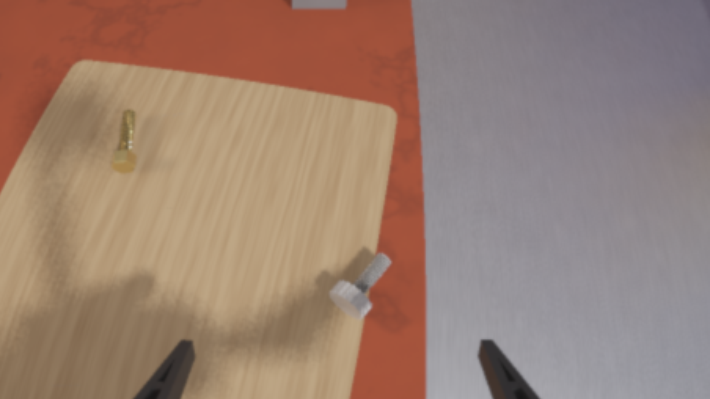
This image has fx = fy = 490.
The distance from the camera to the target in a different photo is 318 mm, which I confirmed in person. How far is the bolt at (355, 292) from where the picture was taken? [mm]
214 mm
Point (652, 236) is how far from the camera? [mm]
1001 mm
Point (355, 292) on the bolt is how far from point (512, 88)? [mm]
1078 mm
